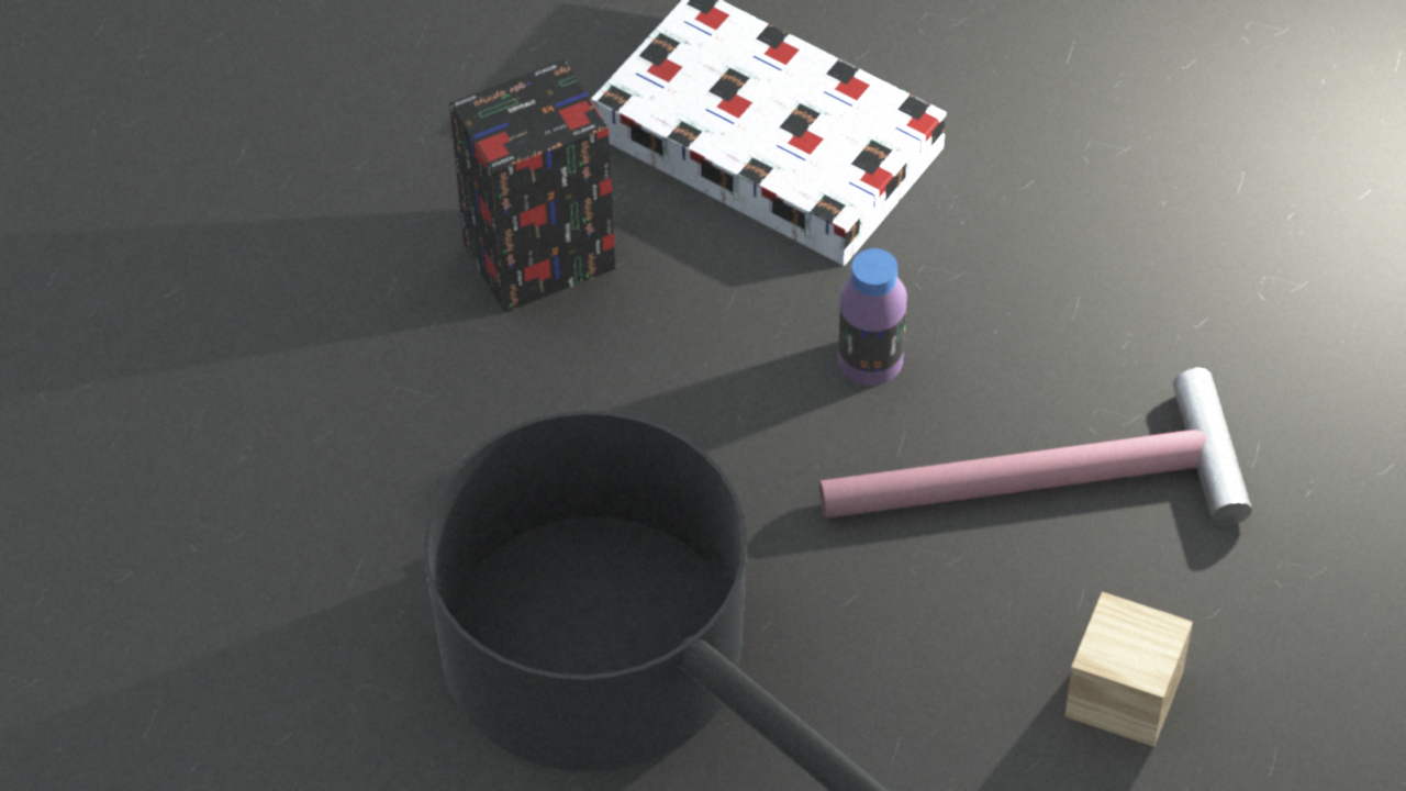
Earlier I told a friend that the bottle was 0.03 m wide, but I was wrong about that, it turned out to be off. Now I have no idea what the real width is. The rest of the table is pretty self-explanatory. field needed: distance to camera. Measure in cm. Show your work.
True size: about 4.3 cm
Edges: (839, 315), (904, 318)
Size in the image = sqrt((904 - 839)^2 + (318 - 315)^2) = 65 px
Focal length: about 3570 px
Depth = focal length * true size / size in the image = 3570 * 4.3 / 65 = 236.2 cm
